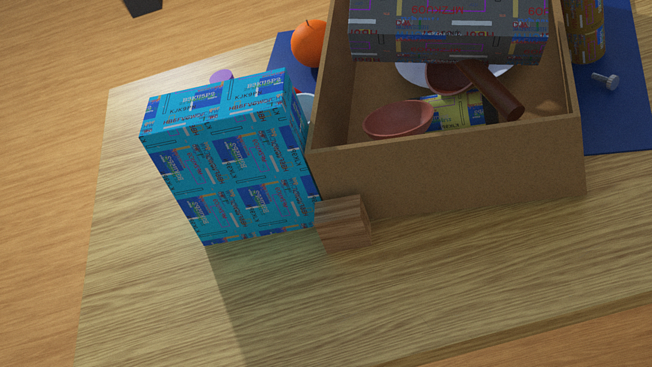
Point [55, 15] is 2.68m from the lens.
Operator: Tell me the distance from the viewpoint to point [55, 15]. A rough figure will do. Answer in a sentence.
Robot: It's 2.68m.
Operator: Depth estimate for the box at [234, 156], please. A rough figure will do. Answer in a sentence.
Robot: It's 0.82m away.
